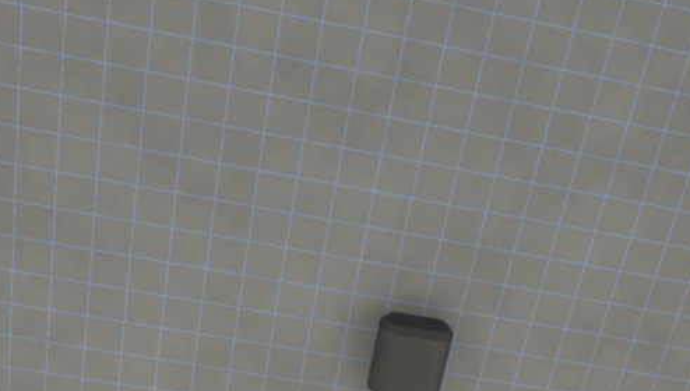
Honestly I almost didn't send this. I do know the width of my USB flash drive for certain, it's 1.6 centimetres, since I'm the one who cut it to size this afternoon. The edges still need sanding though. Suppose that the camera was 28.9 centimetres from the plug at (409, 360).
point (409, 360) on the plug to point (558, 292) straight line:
7.8 centimetres
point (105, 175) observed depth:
28.7 centimetres
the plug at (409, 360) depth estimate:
28.9 centimetres
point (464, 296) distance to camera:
29.6 centimetres
